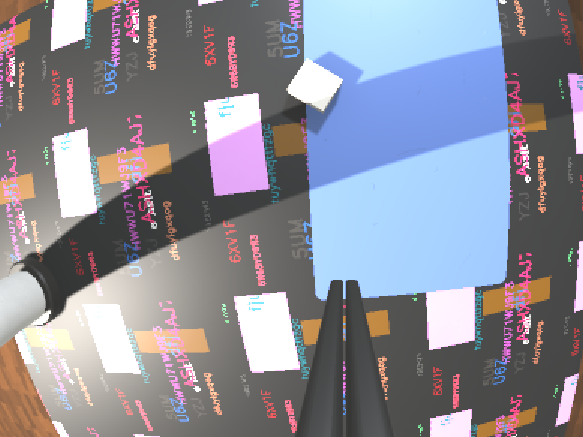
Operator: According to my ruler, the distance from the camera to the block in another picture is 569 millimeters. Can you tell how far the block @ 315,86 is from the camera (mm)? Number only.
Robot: 328
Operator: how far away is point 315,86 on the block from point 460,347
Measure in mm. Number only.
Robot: 336
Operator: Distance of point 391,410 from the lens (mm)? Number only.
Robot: 405
